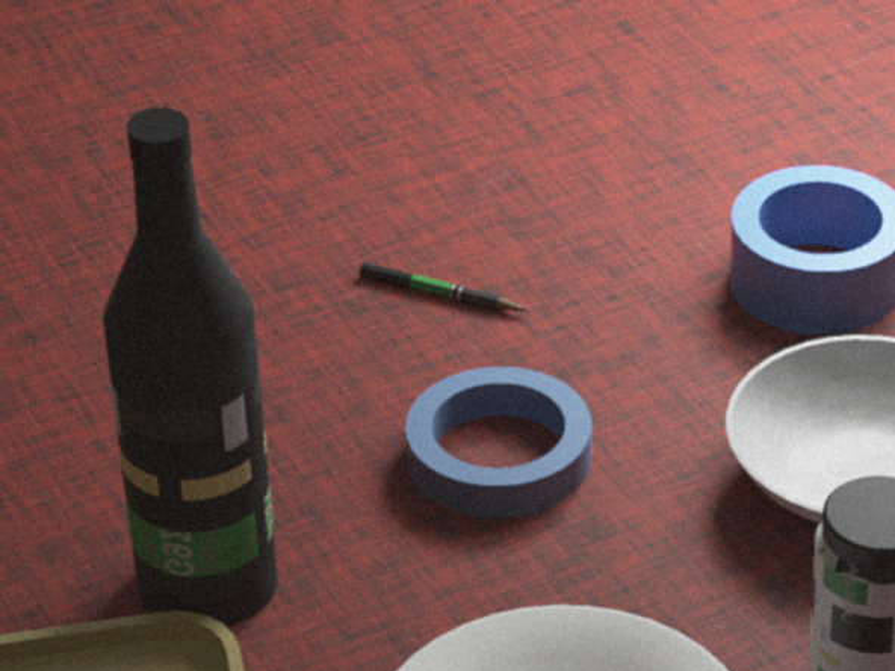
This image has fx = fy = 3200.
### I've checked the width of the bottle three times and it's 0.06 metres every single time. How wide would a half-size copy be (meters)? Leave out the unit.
0.03

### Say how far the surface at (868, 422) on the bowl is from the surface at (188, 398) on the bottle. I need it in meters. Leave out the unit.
0.35

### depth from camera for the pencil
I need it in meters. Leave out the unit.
1.58

